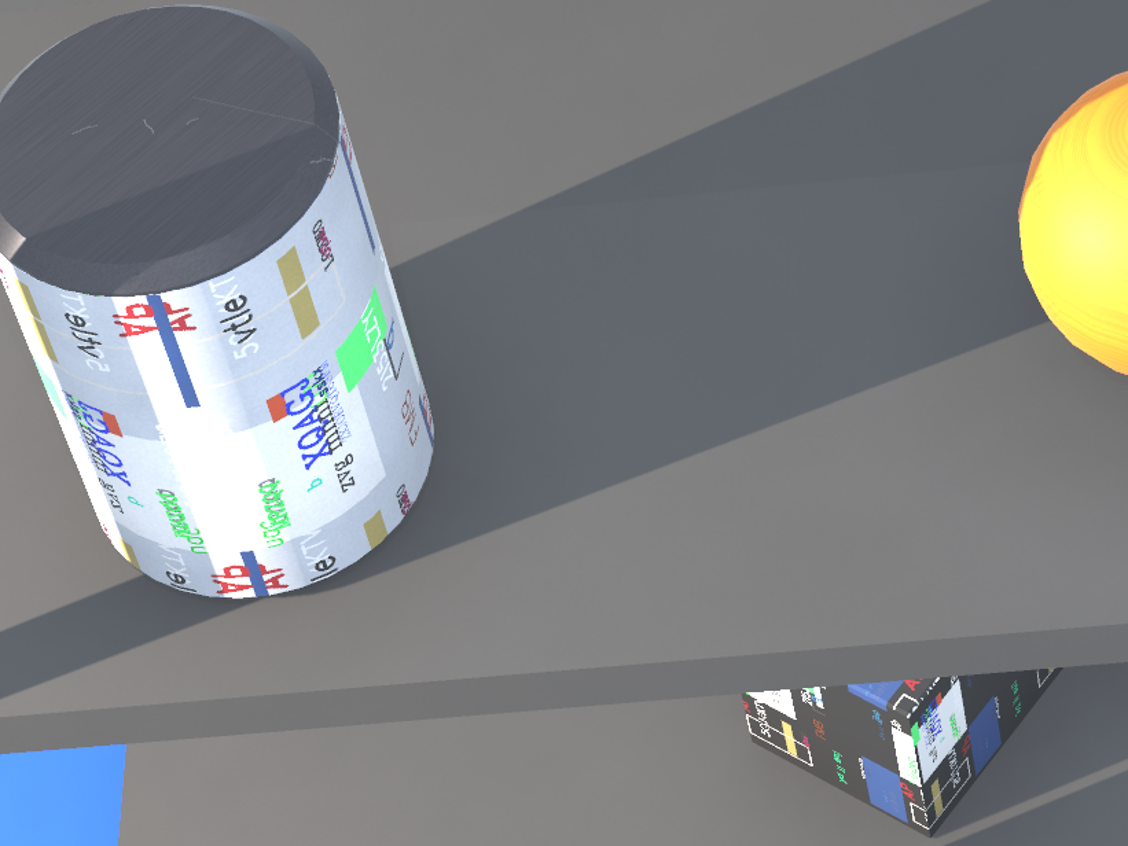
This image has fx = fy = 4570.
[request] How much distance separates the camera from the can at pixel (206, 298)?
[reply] It's roughly 871 mm from the lens.
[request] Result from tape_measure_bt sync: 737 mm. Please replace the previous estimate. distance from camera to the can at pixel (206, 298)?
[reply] No need to estimate: it's 737 mm.
